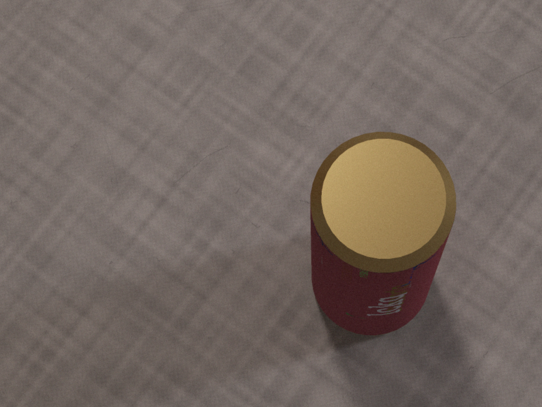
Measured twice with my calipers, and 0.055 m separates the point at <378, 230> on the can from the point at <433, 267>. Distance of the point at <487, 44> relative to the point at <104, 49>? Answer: 0.223 m
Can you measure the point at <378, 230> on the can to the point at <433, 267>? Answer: 0.055 m
